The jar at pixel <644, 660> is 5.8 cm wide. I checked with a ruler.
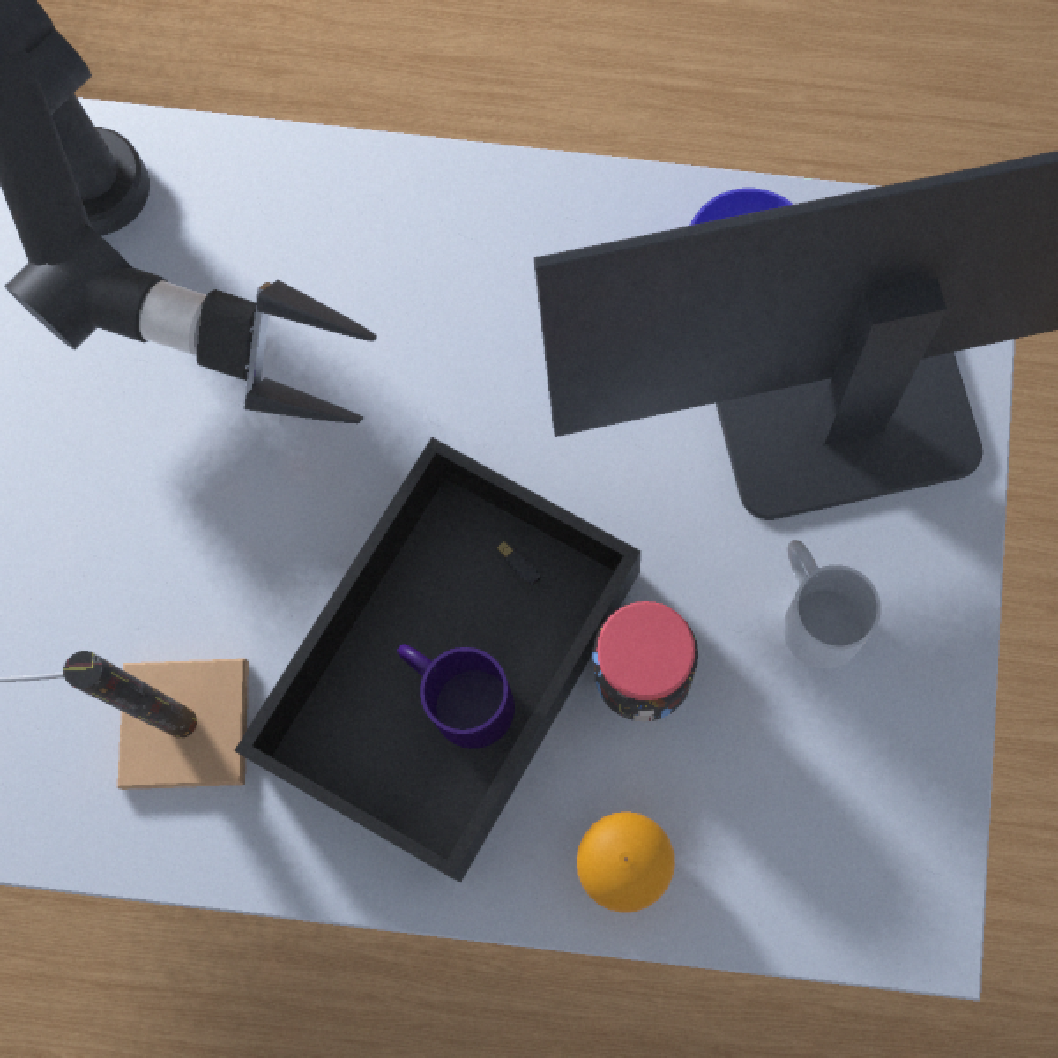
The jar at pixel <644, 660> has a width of 5.8 cm.
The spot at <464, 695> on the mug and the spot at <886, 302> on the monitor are 35.2 cm apart.
